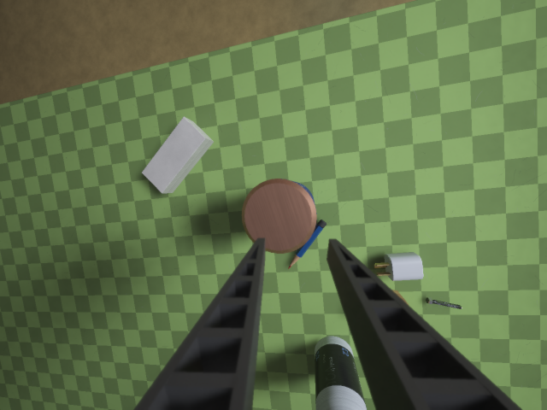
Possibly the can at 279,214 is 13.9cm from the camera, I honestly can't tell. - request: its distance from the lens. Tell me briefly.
17.5cm, roughly.
